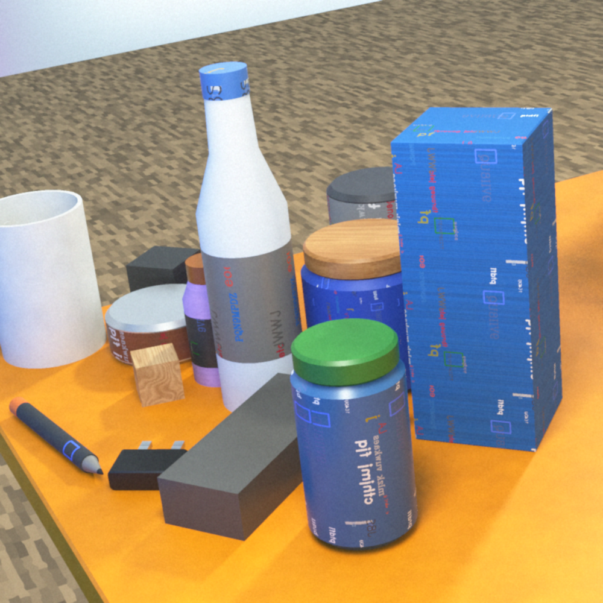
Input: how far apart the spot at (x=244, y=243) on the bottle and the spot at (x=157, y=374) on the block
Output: approx 5.2 inches
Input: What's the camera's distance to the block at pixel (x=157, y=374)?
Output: Maybe 36.2 inches.
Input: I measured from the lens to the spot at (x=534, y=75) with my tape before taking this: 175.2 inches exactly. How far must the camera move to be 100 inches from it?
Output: It works out to 75.2 inches.
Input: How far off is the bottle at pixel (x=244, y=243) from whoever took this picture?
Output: It's 33.2 inches away.
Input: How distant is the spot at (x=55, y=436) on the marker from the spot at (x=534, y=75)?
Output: It comes to 149.4 inches.
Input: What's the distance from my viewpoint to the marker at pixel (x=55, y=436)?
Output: That's 34.4 inches.
